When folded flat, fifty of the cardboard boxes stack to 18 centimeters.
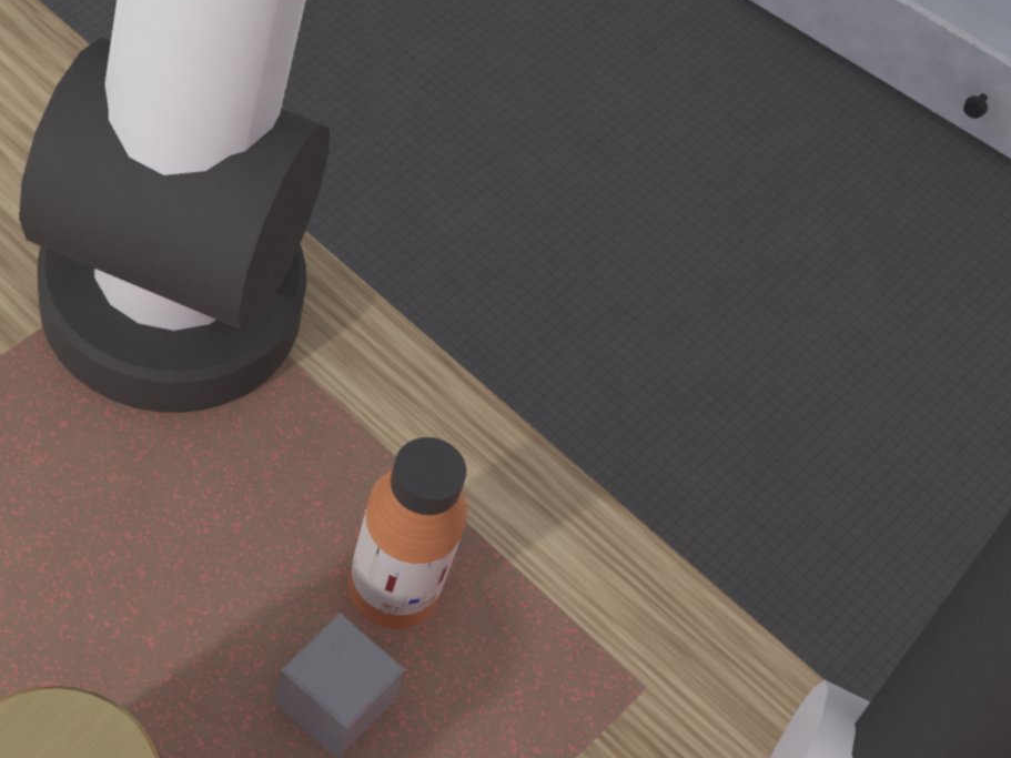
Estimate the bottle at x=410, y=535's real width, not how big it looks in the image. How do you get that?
Depth ≈ 73.6 cm
Edge pixels: (364, 517), (456, 548)
Apparent size = √((456 - 364)² + (548 - 517)²) = 97 px
Focal length ≈ 1740 px
True size = depth · apparent size / focal length = 73.6 · 97 / 1740 = 4.1 cm
